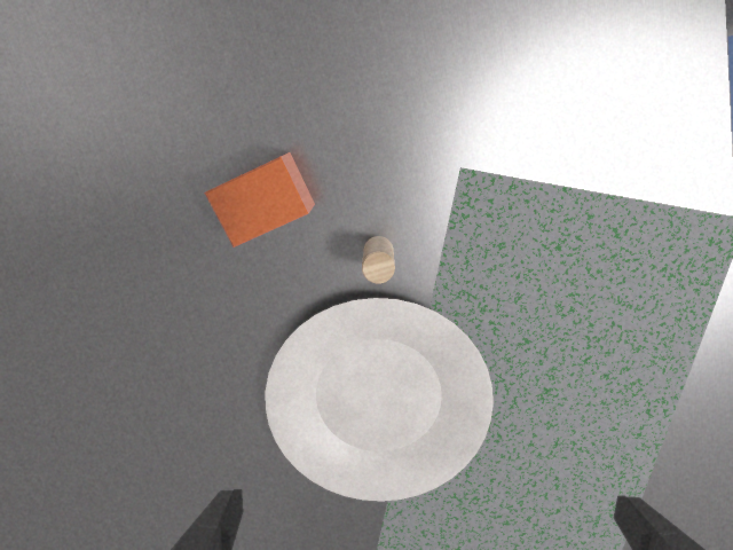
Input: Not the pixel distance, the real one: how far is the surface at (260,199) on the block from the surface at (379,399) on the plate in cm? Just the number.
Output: 19.5
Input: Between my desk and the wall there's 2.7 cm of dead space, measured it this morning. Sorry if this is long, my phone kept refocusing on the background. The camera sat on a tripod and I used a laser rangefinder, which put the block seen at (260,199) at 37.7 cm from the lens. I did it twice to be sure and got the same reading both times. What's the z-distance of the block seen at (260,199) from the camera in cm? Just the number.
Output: 37.7
